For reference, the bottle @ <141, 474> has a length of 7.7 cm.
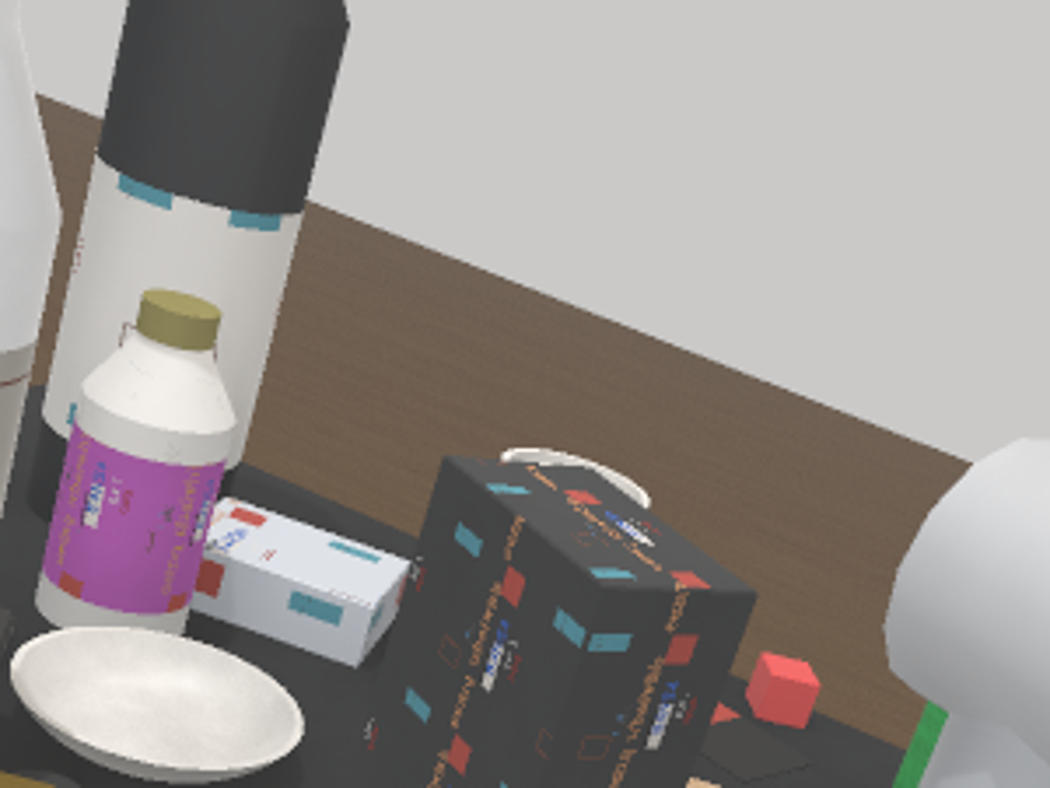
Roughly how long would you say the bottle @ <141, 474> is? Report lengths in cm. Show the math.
Real span = 7.7 cm (from the question)
So the length is 7.7 cm.
